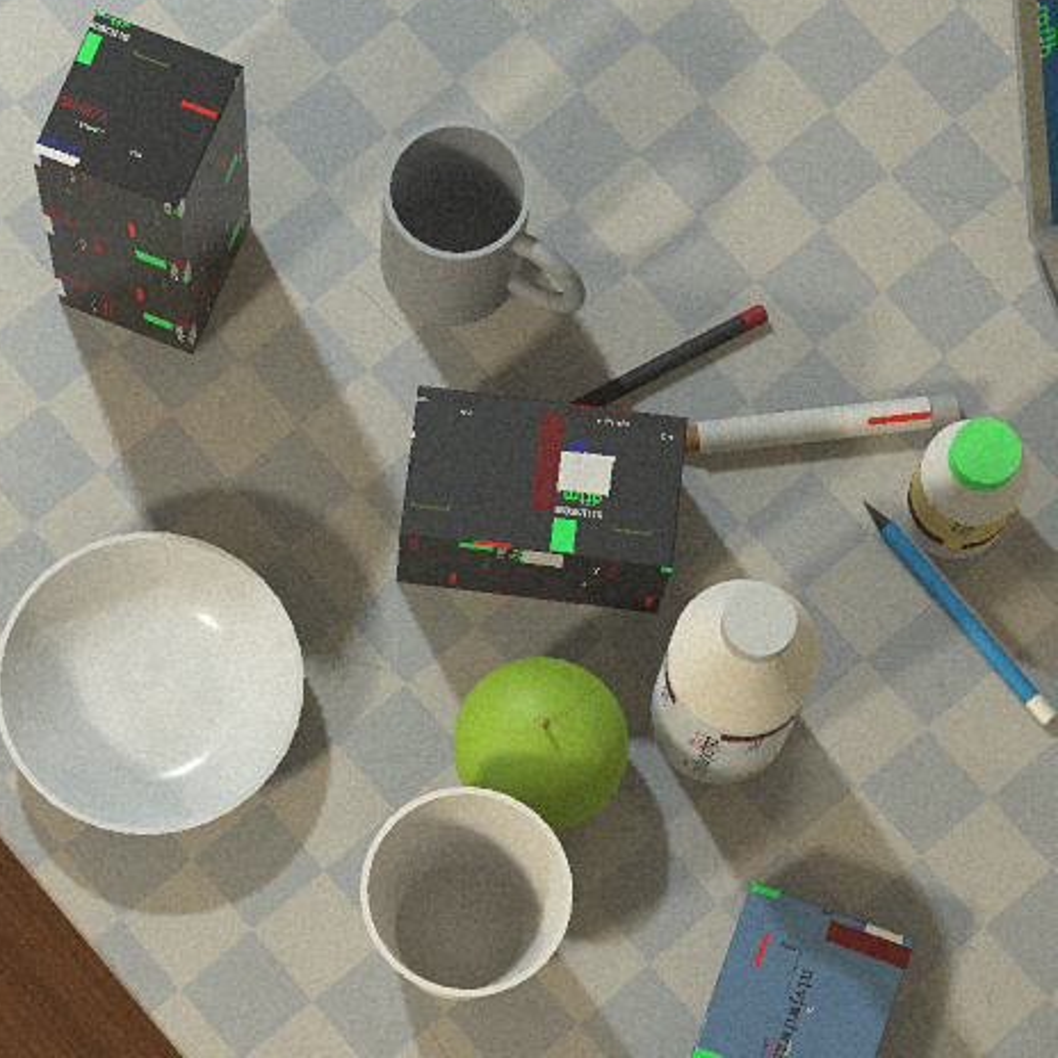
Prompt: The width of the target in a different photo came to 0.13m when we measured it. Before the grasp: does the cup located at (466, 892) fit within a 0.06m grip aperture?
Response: No.

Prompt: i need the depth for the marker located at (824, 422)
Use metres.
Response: 1.81

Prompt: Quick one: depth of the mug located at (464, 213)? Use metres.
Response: 1.85

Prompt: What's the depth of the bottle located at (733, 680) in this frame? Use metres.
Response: 1.64

